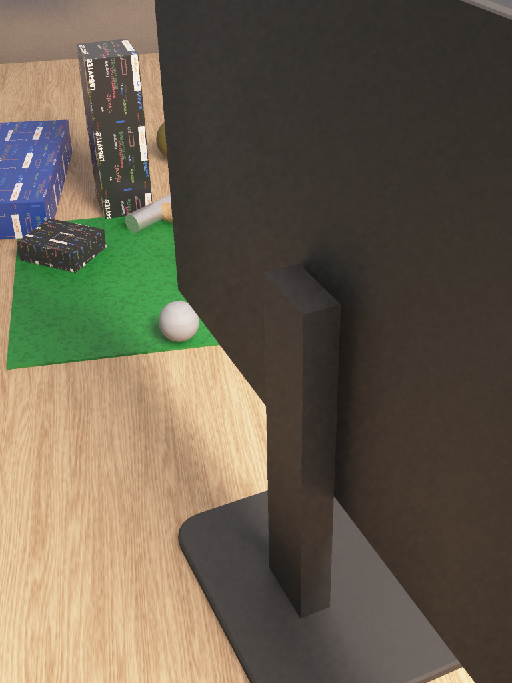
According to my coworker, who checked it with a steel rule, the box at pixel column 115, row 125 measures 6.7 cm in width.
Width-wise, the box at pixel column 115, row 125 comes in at 6.7 cm.
